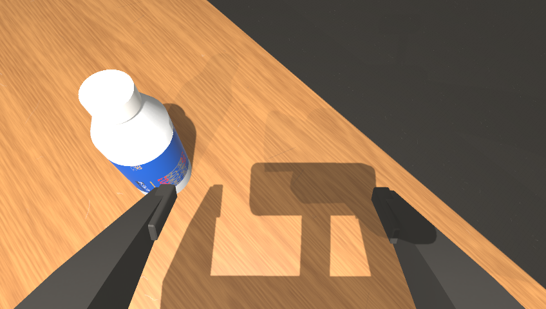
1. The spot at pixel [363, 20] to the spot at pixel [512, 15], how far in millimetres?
773 millimeters
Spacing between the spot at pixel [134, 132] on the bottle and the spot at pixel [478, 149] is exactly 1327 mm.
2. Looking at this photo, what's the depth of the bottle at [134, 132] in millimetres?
188 millimeters
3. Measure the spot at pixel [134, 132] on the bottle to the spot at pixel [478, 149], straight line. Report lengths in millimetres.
1327 millimeters
